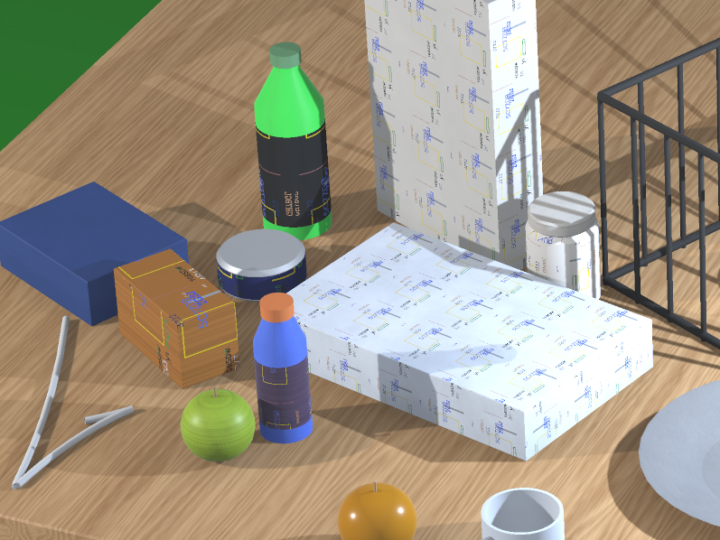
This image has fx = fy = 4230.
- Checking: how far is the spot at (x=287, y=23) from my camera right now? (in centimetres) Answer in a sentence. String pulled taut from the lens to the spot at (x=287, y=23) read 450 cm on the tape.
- The distance from the camera to the spot at (x=287, y=23) is 450 cm.
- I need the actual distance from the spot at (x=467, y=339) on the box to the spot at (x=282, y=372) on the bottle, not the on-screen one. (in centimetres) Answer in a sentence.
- A string stretched from the spot at (x=467, y=339) on the box to the spot at (x=282, y=372) on the bottle would measure 18 cm.
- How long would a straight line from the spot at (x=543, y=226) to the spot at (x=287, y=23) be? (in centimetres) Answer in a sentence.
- Measured in 3D, the distance from the spot at (x=543, y=226) to the spot at (x=287, y=23) is 67 cm.
